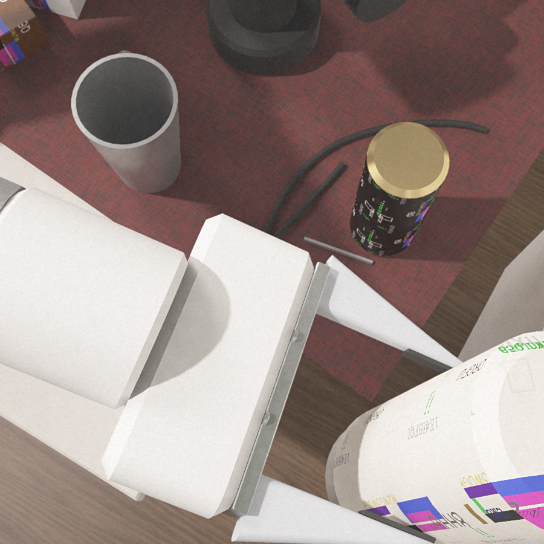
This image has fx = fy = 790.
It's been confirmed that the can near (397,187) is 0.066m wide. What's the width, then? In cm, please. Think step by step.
Real size = 6.6 cm (your figure)
No estimate is needed, so the answer is 6.6 cm.
